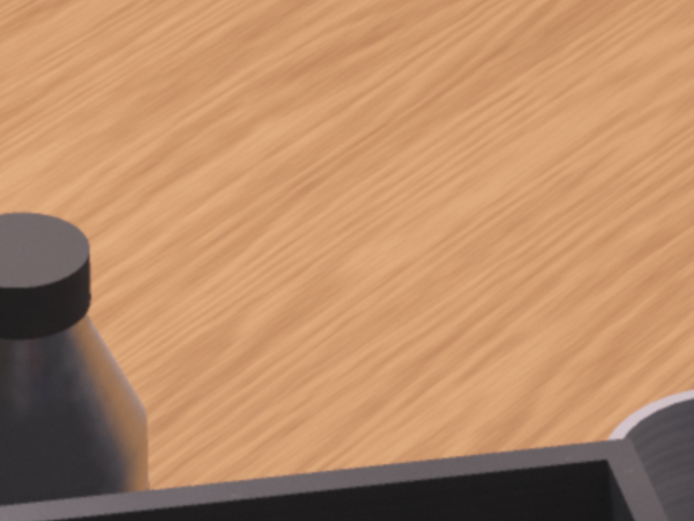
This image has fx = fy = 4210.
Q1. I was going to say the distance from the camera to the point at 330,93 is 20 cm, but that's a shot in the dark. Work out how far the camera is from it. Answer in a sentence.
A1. Along the camera's viewing axis, the point at 330,93 is 124 cm out.

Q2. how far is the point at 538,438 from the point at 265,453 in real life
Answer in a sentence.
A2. The segment joining the point at 265,453 and the point at 538,438 has a length of 7.1 cm.

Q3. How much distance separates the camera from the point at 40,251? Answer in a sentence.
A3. Seen from the camera, the point at 40,251 lies at a depth of 88.8 cm.

